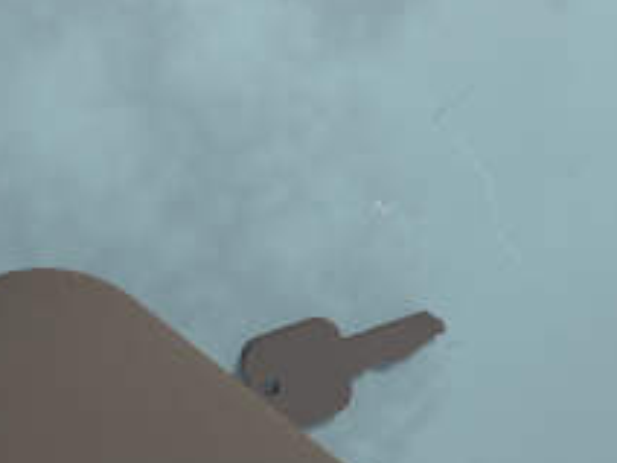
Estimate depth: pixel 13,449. The camera is 2.8 in from pixel 13,449.
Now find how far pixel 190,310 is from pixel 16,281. About 1.5 in, straight-line.
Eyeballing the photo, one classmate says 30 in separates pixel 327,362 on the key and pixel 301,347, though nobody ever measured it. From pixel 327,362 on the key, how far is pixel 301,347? My estimate is 0.3 in.
